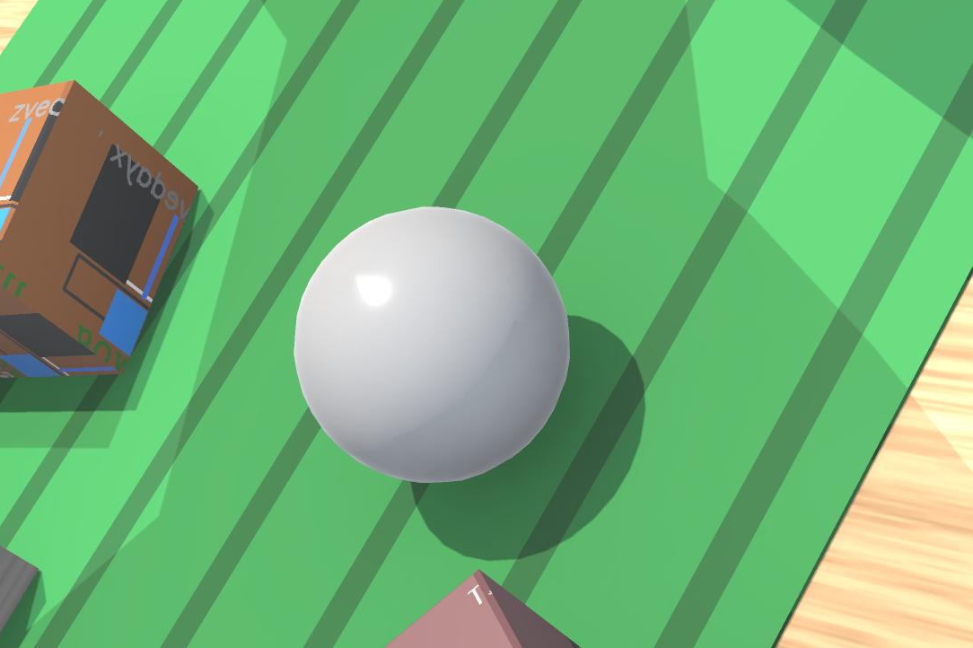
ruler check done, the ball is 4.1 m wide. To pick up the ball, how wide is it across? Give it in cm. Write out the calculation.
4.1 m can't be right, so I'll go by the picture.
Distance ≈ 27.3 cm
Edges: (334, 247), (529, 441)
Span in the image = √((529 − 334)² + (441 − 247)²) = 275 px
Focal length ≈ 1810 px
Actual span = distance × span in the image ÷ focal length = 27.3 × 275 ÷ 1810 = 4.1 cm
